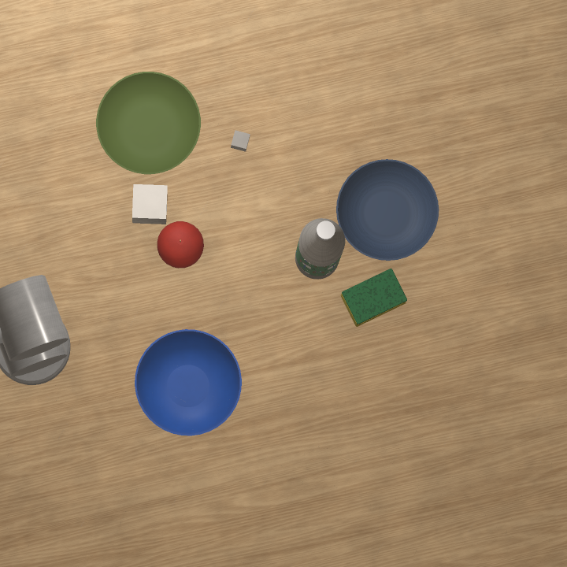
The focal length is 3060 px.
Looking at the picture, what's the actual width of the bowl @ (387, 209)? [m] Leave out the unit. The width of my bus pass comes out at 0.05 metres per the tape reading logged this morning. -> 0.17
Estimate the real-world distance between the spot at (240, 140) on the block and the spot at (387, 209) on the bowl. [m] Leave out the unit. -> 0.28
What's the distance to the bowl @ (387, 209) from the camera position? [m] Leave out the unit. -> 5.27
